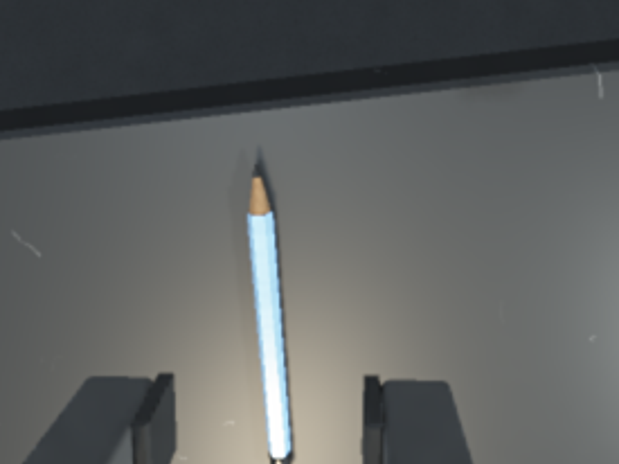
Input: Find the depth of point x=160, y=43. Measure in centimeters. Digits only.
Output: 98.5
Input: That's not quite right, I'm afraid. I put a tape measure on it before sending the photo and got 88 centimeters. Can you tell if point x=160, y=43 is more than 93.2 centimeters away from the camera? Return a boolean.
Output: false
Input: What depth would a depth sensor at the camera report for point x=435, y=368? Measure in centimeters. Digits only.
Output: 21.5
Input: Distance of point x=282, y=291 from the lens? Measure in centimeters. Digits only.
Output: 20.8
